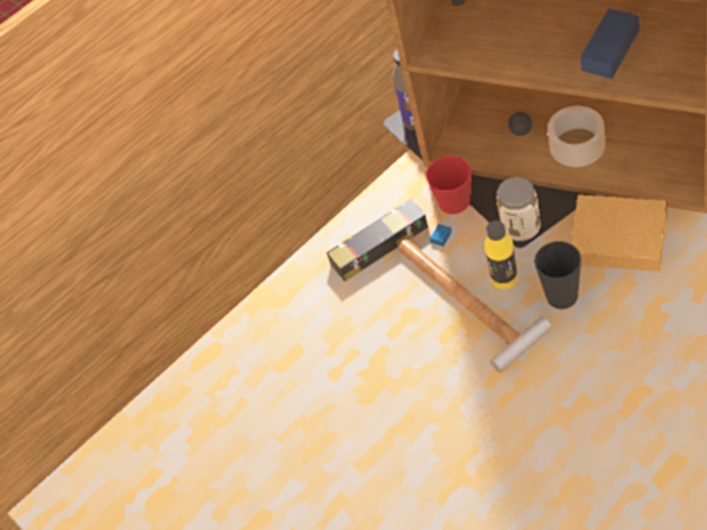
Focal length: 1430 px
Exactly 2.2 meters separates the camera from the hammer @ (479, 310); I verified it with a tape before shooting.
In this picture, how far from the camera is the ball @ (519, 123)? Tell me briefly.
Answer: The depth is 2.39 meters.
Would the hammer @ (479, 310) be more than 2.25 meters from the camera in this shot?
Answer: no
